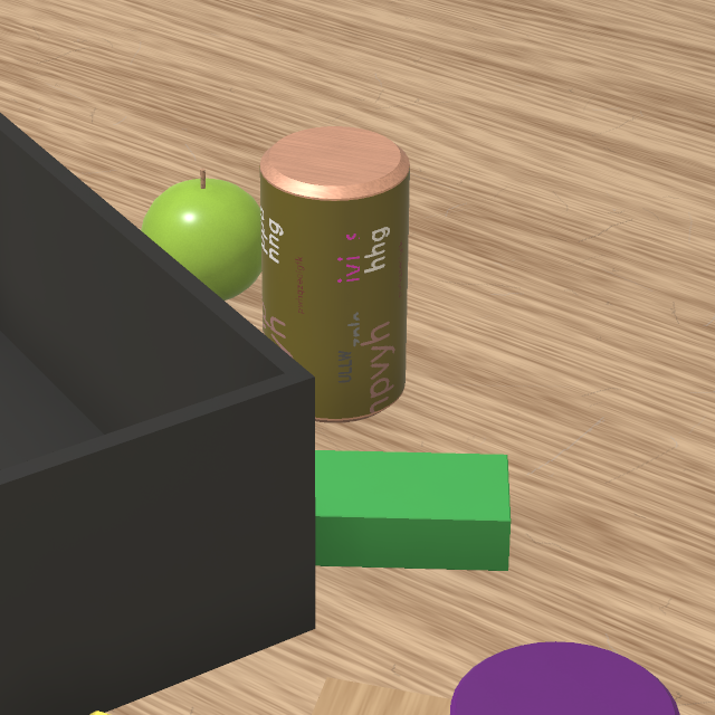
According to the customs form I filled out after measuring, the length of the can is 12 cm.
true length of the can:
12 cm
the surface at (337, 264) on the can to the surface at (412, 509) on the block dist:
10.8 cm
